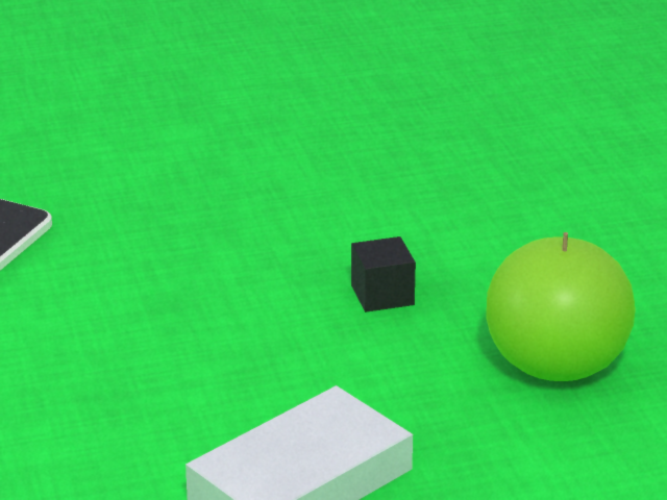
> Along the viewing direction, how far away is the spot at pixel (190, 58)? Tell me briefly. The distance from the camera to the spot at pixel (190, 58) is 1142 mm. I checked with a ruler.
The spot at pixel (190, 58) sits 1142 mm from the camera.
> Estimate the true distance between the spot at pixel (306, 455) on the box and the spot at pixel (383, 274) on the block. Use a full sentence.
Taking depth into account, the spot at pixel (306, 455) on the box and the spot at pixel (383, 274) on the block are 142 mm apart.
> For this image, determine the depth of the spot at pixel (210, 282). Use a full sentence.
Along the camera's viewing axis, the spot at pixel (210, 282) is 928 mm out.
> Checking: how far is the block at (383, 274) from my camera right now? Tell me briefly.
The block at (383, 274) is at a depth of 897 mm.
